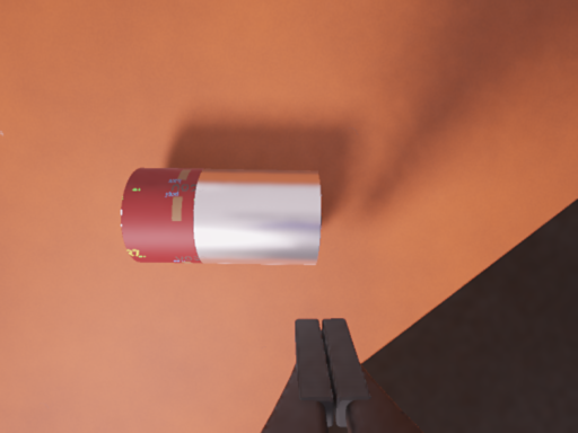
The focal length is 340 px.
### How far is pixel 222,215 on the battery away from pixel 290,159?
0.042 m

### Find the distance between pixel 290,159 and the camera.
0.131 m

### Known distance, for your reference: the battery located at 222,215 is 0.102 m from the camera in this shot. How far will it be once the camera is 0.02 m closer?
0.082 m

